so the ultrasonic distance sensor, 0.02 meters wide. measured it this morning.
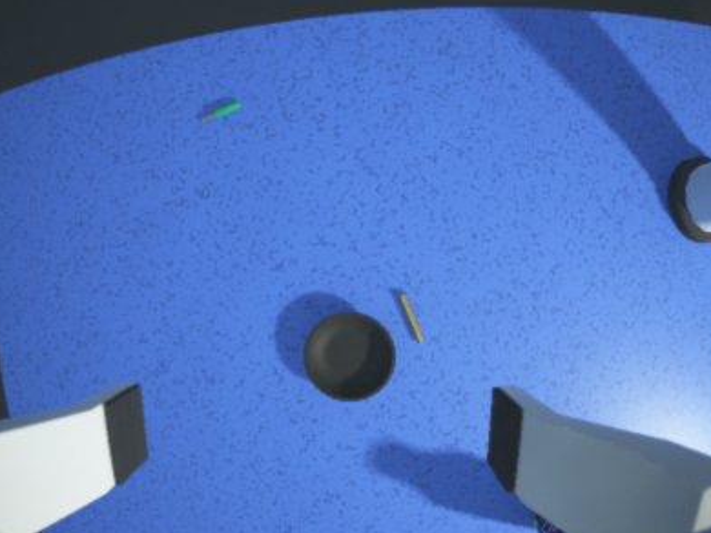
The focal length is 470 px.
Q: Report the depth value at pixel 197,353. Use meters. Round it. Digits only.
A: 0.41
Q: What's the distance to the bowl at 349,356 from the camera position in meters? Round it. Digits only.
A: 0.4
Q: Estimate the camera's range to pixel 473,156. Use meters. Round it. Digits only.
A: 0.4
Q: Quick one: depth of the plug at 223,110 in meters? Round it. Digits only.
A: 0.4
